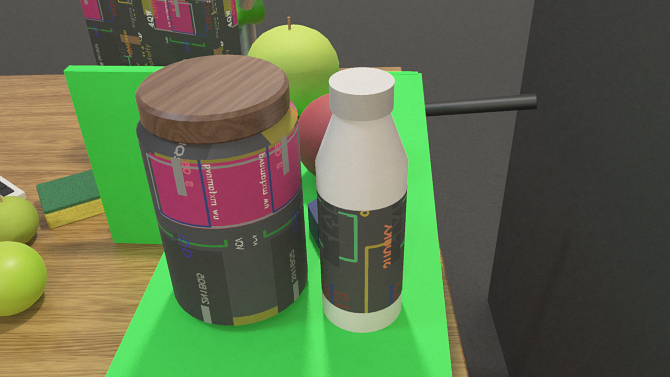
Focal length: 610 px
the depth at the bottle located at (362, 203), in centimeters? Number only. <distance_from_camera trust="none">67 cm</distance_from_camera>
29
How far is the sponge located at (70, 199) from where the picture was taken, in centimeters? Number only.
82.4
